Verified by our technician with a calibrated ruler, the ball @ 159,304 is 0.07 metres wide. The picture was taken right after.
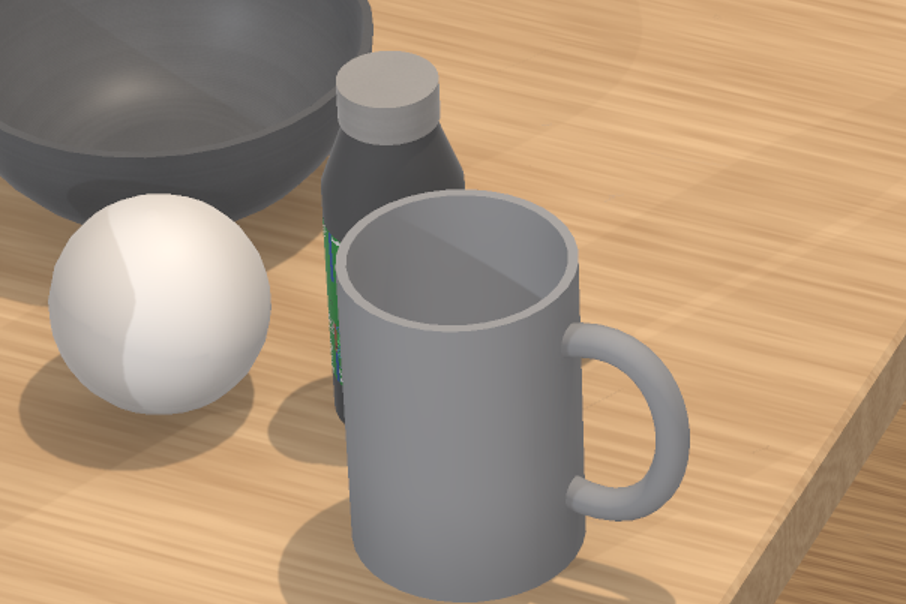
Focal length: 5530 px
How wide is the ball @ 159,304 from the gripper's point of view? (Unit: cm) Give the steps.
Real size = 7.0 cm (as stated)
So the width is 7.0 cm.
